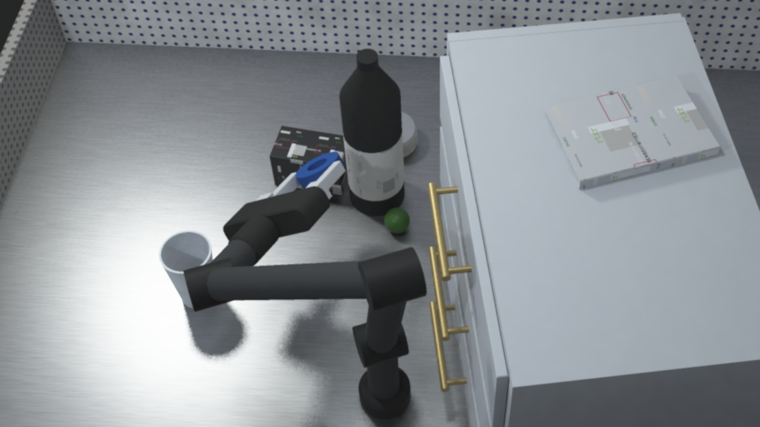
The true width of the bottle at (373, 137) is 8 cm.
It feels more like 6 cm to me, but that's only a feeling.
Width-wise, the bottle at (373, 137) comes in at 8 cm.
